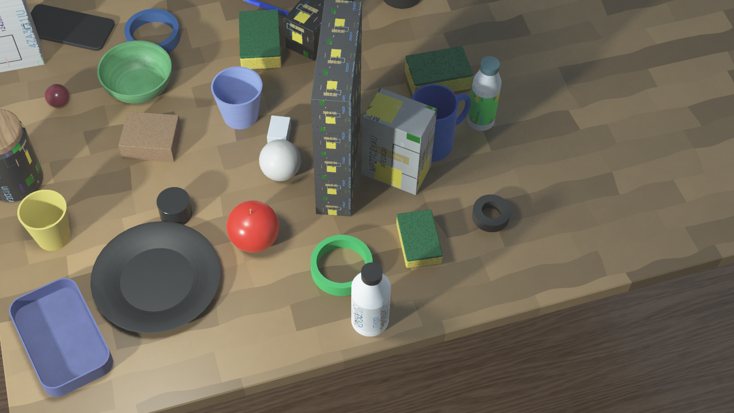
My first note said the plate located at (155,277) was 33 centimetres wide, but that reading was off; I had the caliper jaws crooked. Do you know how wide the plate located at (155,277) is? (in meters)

roughly 0.19 metres

